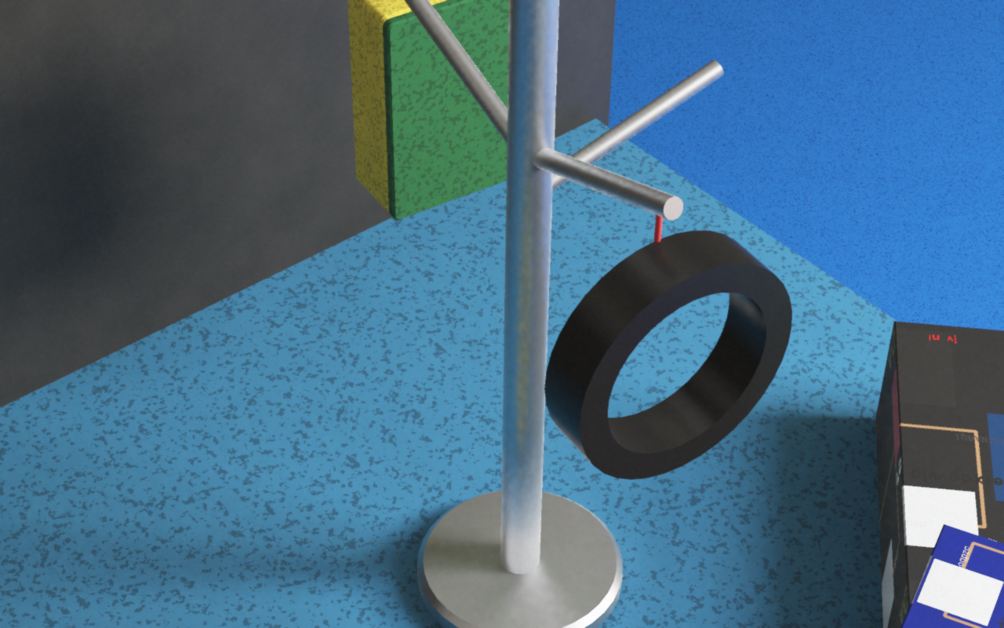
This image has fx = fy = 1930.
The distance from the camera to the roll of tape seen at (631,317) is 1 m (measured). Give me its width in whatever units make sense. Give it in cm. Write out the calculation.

Distance from the camera ~ 100.0 cm, as given
Edges: (575, 445), (759, 261)
Size in pixels = sqrt((759 - 575)**2 + (445 - 261)**2) = 260 px
Real size = distance from the camera * size in pixels / focal length = 100.0 * 260 / 1930 = 13.5 cm
